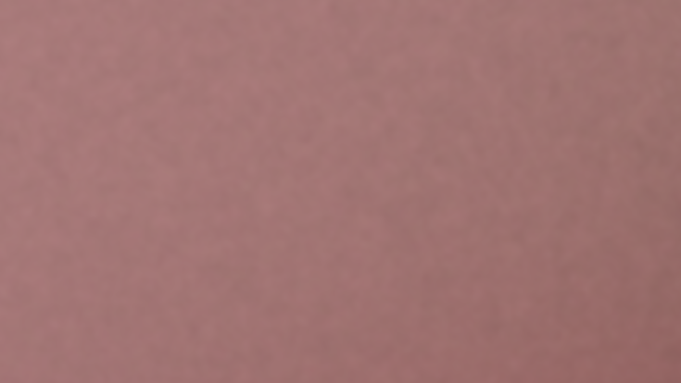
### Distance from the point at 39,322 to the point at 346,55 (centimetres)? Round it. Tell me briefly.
Approximately 7 centimetres.

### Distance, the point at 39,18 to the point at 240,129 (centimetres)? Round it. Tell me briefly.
Estimated: 5 centimetres.

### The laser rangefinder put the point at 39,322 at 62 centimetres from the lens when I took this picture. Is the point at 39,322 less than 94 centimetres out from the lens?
yes

